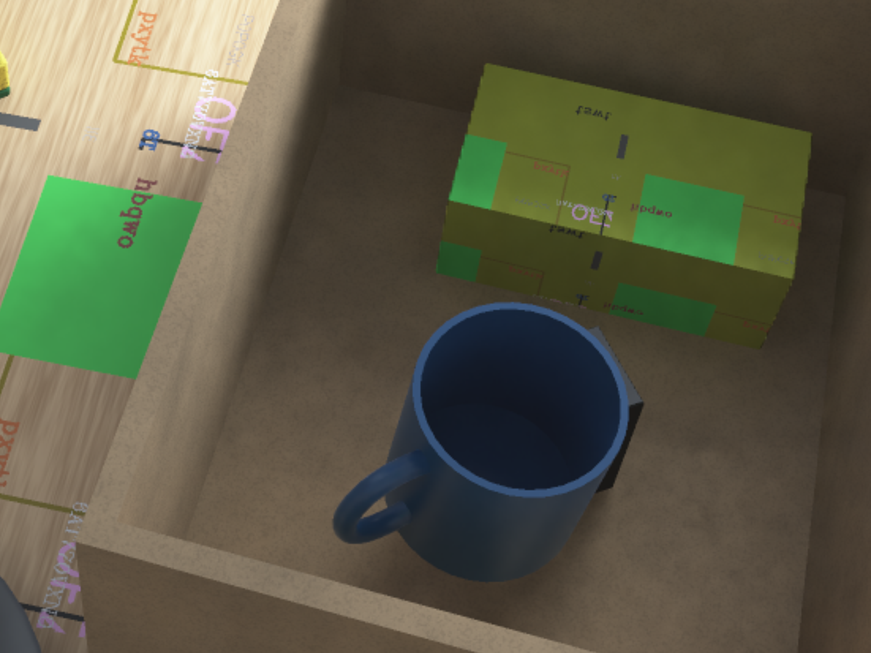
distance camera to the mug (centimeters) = 77.1
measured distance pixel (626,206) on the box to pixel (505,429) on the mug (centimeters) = 15.6
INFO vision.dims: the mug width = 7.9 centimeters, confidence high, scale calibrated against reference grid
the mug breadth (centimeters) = 7.9
